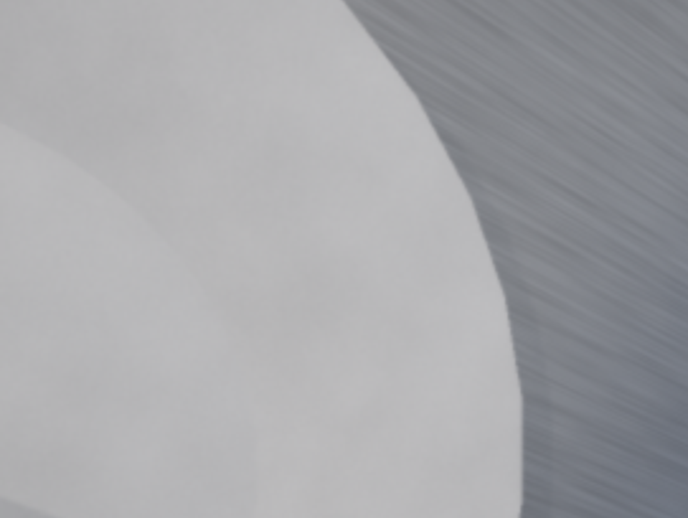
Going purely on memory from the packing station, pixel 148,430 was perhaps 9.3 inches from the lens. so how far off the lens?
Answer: Around 6.8 inches.
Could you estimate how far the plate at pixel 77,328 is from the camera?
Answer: It's 6.6 inches away.
